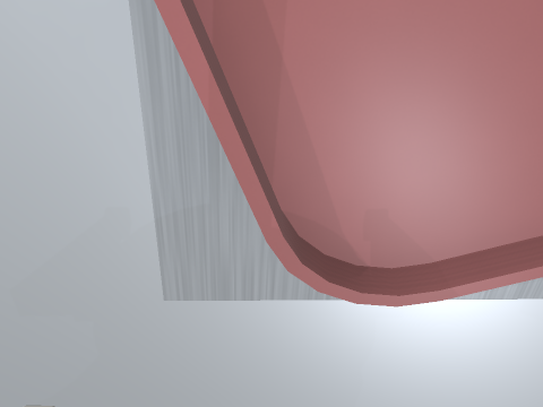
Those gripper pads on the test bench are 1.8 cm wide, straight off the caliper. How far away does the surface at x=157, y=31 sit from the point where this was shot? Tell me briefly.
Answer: About 17 cm from the camera.
